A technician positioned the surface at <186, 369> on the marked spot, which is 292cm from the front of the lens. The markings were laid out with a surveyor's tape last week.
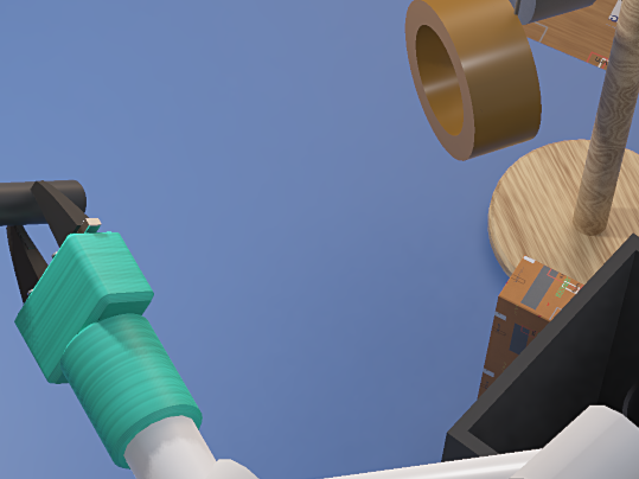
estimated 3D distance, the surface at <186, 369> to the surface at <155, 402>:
46cm.
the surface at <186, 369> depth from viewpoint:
292cm.
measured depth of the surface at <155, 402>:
246cm.
